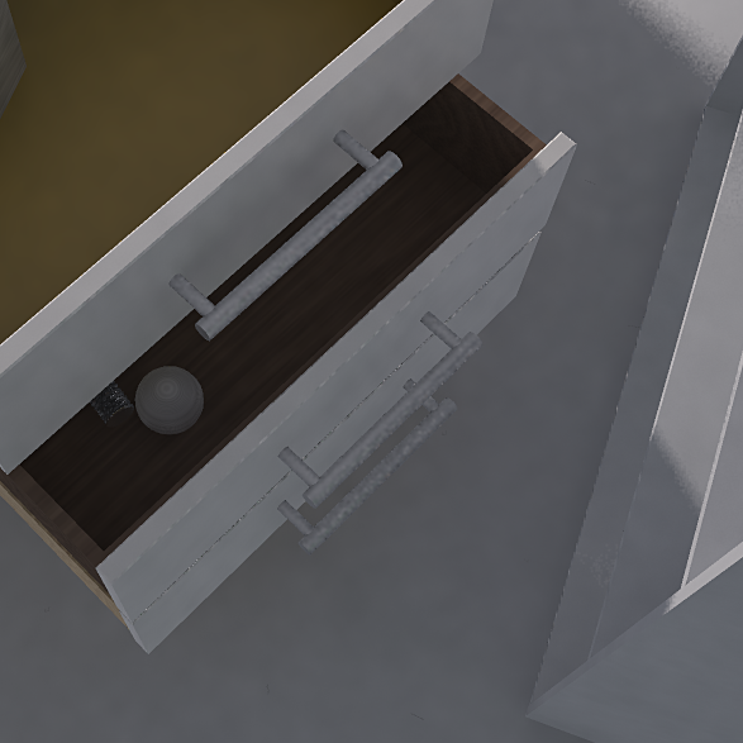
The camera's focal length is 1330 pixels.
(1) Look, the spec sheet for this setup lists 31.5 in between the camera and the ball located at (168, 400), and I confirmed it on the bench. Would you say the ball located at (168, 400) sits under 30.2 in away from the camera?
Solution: No.
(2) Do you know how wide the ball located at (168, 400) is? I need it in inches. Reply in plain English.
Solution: 1.6 in wide.
